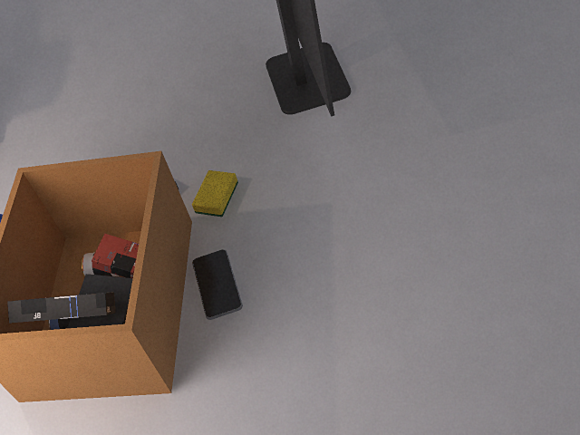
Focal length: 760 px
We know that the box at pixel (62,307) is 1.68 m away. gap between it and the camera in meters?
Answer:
1.68
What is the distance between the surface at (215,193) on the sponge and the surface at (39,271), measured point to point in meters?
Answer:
0.5
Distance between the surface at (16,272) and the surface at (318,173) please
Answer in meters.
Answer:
0.83
